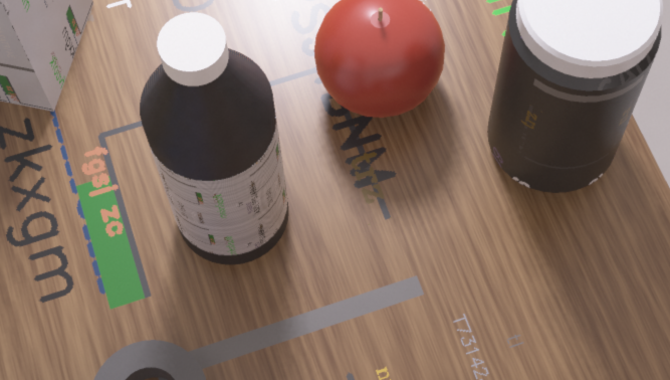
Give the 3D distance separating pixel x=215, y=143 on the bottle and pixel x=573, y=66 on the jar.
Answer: 0.173 m
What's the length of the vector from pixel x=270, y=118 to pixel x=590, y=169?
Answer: 0.198 m
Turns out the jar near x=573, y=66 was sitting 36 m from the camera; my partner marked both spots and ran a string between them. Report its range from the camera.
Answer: Roughly 0.588 m. The 36 m figure must have the wrong number or unit.
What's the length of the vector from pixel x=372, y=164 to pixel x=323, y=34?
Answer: 0.082 m
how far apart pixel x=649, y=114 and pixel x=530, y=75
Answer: 1.237 m
